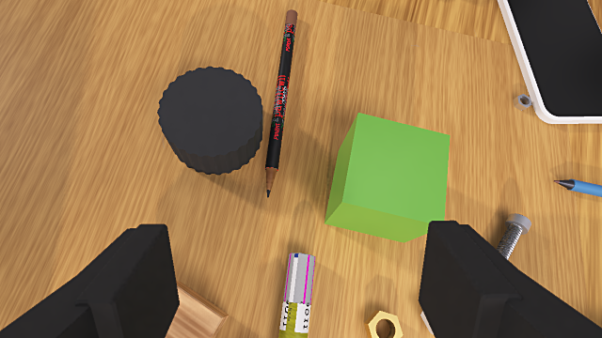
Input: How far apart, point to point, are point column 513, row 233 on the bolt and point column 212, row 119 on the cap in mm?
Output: 183 mm.
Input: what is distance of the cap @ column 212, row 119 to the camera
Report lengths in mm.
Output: 188 mm.
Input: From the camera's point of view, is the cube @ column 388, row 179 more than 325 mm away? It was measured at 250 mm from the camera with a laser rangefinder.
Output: No.
